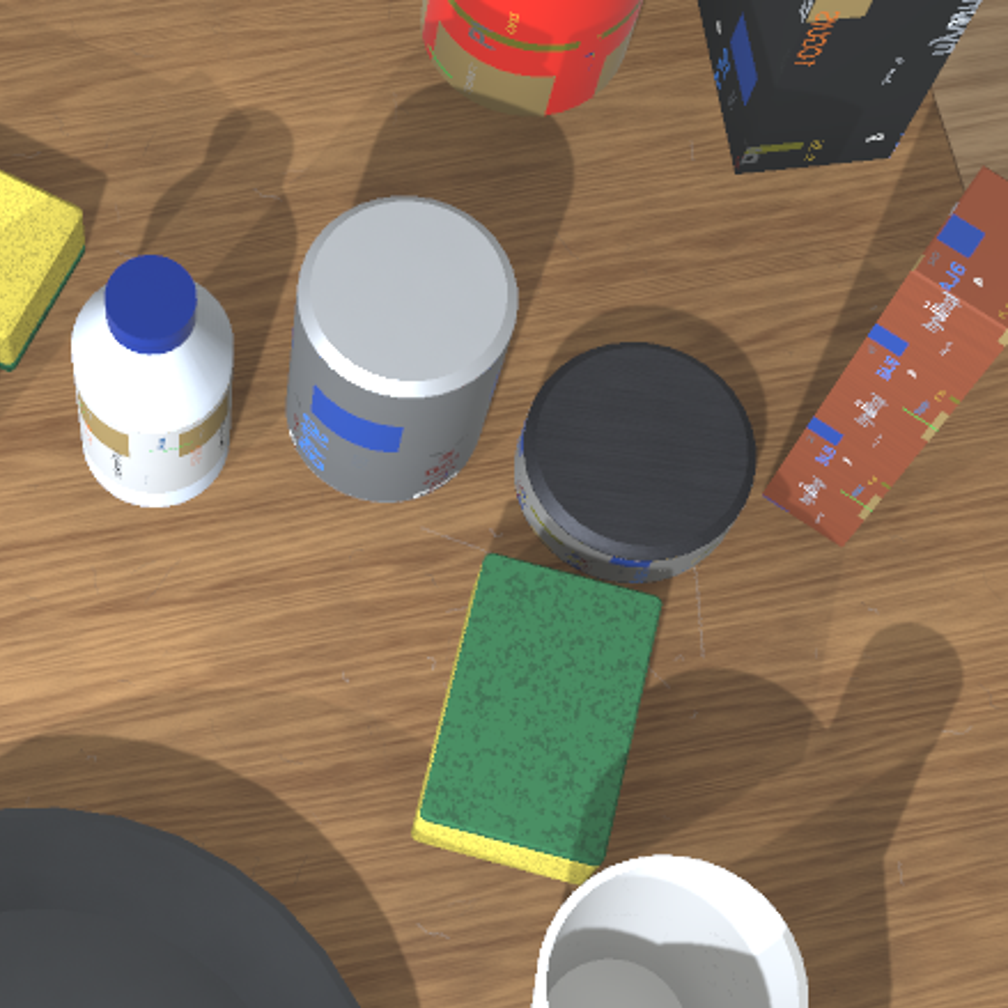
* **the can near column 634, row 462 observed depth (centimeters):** 85
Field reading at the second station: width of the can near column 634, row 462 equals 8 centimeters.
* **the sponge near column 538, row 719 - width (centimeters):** 6
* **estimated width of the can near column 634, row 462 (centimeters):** 8
